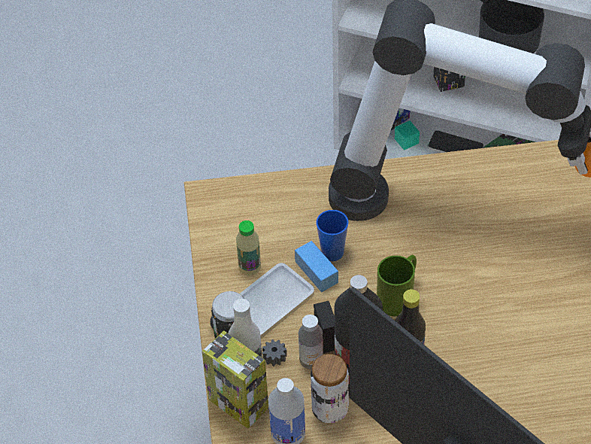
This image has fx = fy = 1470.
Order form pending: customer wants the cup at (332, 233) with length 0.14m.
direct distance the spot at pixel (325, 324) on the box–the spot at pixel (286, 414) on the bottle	0.23m.
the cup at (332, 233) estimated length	0.1m.
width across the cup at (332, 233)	0.06m.
